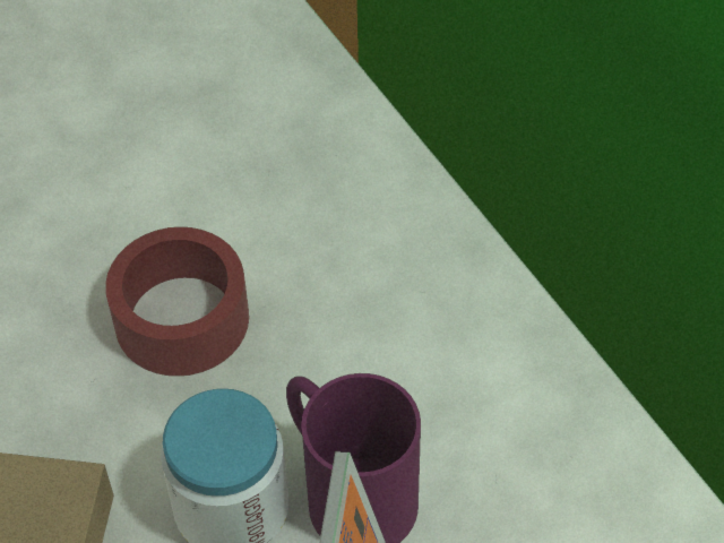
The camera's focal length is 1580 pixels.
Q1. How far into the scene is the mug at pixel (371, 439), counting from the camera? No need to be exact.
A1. 108 cm.

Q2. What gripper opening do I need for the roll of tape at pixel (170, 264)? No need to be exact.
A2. 10 cm.

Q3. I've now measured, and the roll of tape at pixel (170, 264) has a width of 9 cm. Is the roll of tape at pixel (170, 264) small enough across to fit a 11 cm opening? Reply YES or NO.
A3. YES.

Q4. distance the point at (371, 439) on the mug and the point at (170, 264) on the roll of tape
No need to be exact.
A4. 20 cm.

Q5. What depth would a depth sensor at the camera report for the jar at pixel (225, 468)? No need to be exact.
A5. 92 cm.

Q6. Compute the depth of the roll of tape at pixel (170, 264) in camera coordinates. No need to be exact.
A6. 111 cm.

